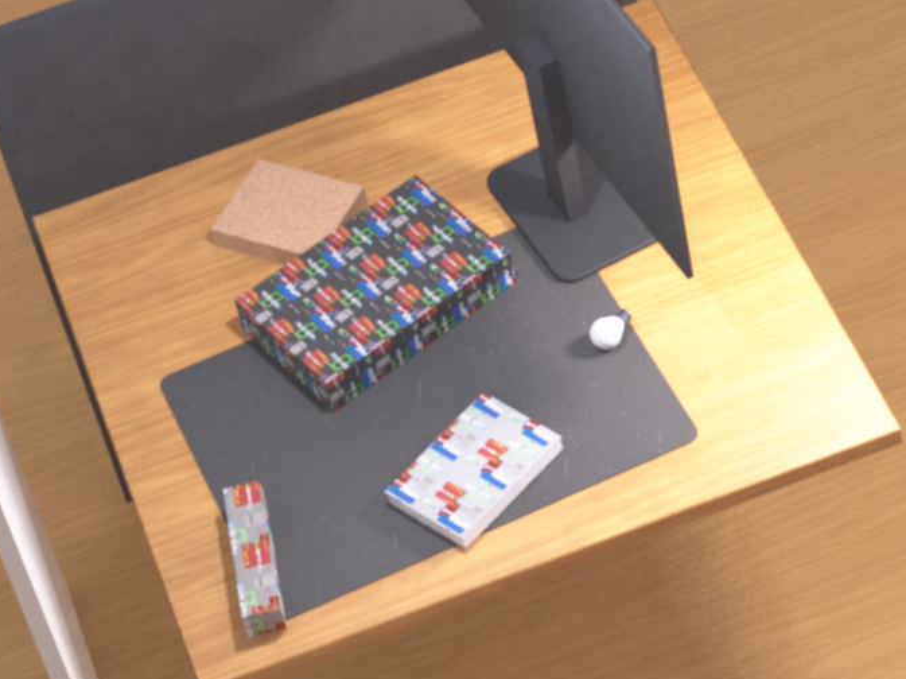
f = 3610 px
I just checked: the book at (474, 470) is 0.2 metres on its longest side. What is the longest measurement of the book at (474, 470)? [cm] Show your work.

Actual size = 20.0 cm (given)
No estimate is needed, so the answer is 20.0 cm.
